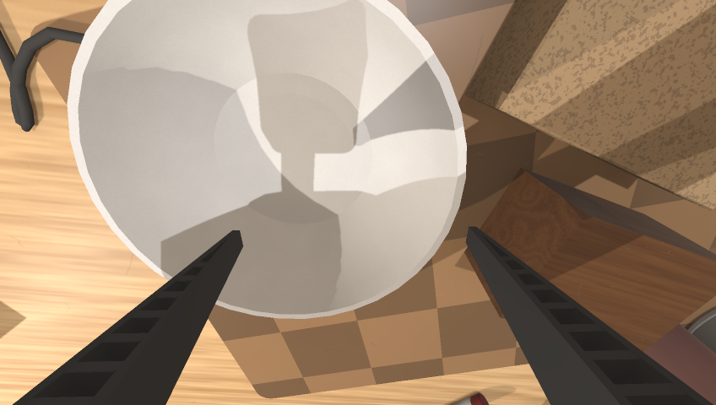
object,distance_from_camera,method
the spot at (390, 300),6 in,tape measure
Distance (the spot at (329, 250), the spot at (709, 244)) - 7.2 in
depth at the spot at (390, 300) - 6 in
